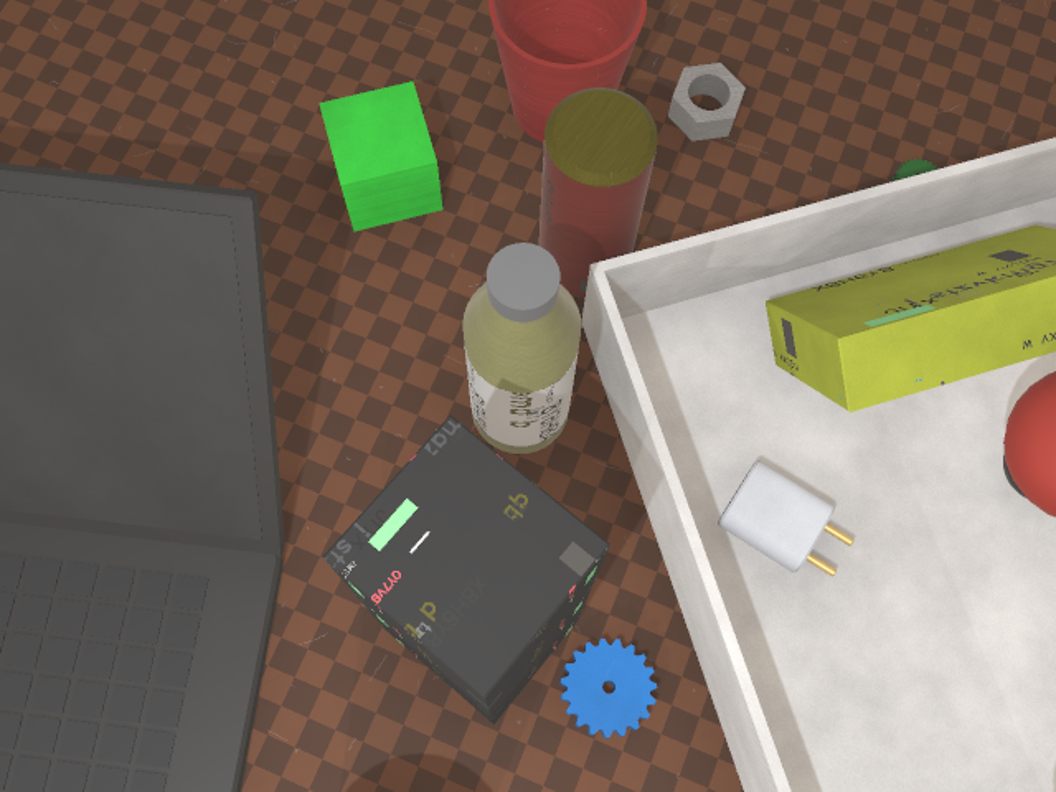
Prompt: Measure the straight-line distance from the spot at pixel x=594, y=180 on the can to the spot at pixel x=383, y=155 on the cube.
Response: 14.6 cm

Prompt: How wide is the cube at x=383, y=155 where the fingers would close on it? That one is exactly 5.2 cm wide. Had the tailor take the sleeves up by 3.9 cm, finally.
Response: 5.2 cm

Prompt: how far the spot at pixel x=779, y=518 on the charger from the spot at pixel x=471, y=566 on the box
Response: 24.2 cm

